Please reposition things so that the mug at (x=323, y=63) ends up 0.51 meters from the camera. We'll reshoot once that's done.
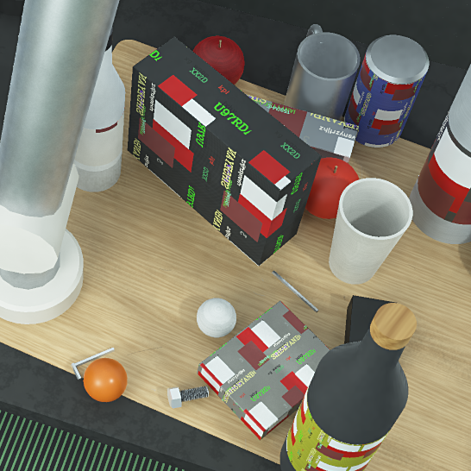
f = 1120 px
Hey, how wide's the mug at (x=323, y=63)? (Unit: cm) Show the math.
Depth ≈ 120.4 cm
Edge pixels: (294, 62), (353, 82)
Span in pixels = sqrt((353 - 294)^2 + (82 - 62)^2) = 62 px
Real span = depth * span in pixels / focal length = 120.4 * 62 / 1120 = 6.7 cm
